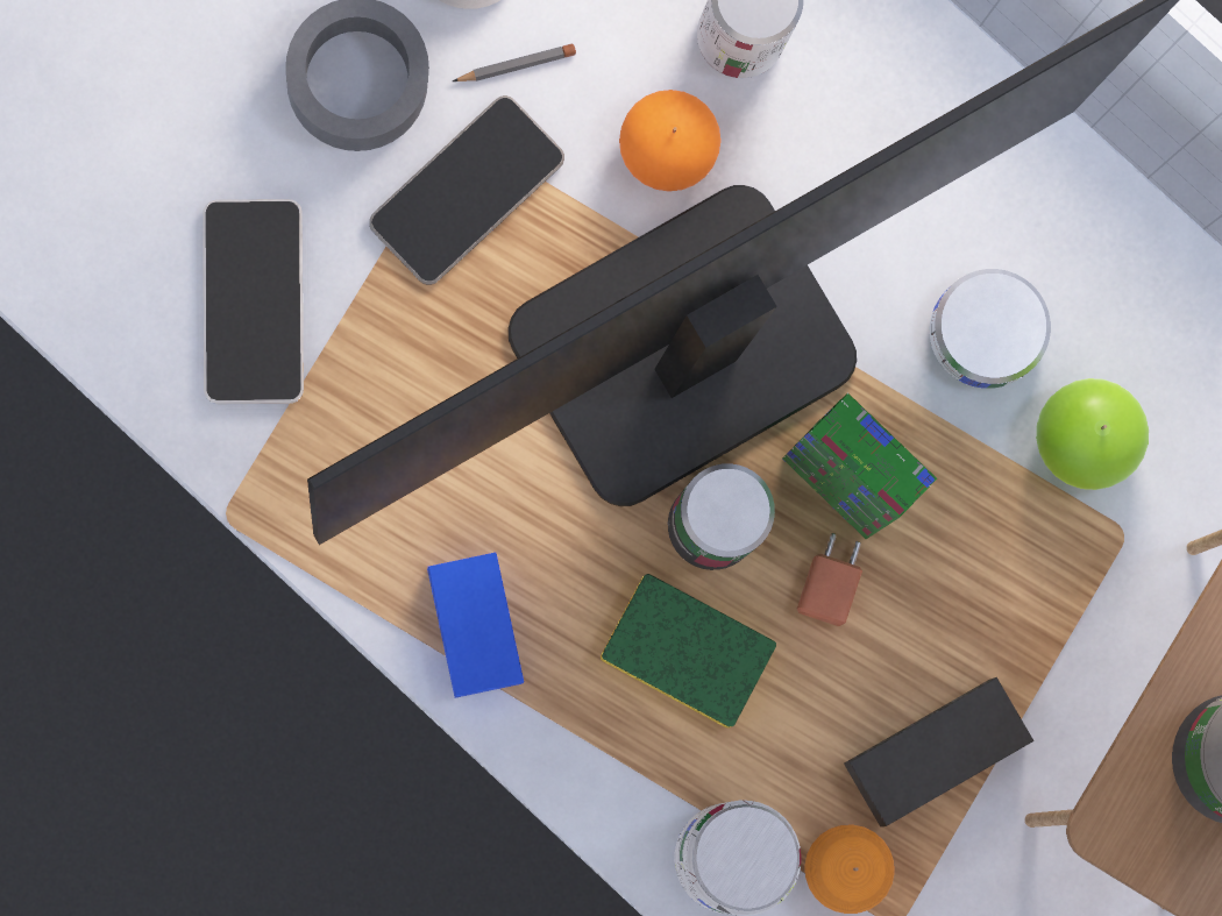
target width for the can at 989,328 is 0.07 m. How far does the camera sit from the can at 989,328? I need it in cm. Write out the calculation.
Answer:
Actual span ~ 8.9 cm
Edges: (947, 371), (1033, 285)
Span in the image = sqrt((1033 - 947)**2 + (371 - 285)**2) = 122 px
Focal length ~ 3790 px
Depth = focal length * actual span / span in the image = 3790 * 8.9 / 122 = 276.5 cm
